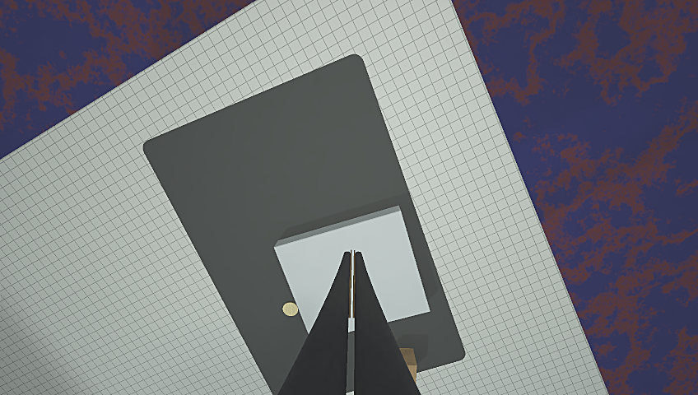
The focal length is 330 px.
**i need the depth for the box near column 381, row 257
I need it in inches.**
13.8

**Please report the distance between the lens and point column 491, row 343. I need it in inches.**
15.6

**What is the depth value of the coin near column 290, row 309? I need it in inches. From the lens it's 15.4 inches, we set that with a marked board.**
15.4

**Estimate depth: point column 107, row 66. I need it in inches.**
45.1

